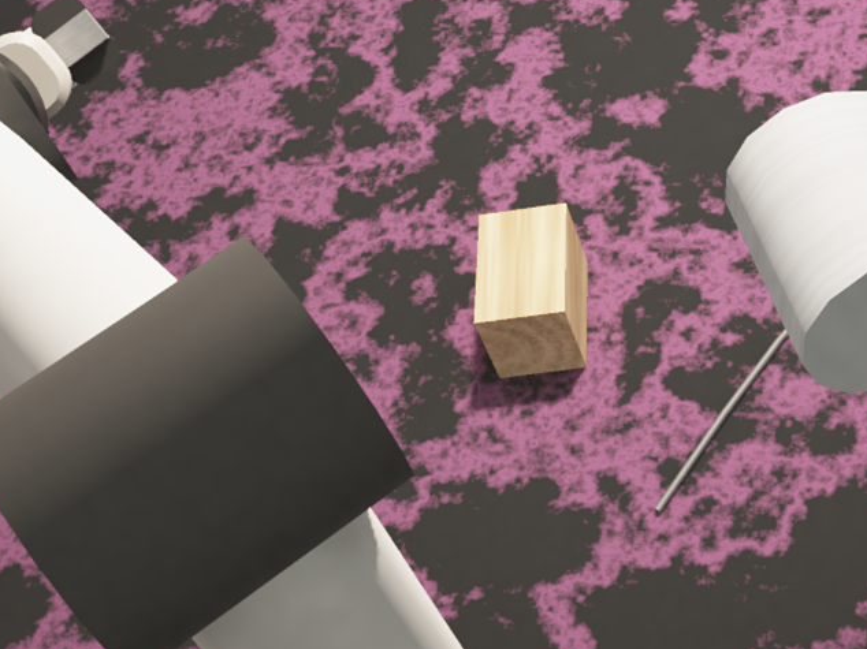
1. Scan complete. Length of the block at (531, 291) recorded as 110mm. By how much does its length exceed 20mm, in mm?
90mm
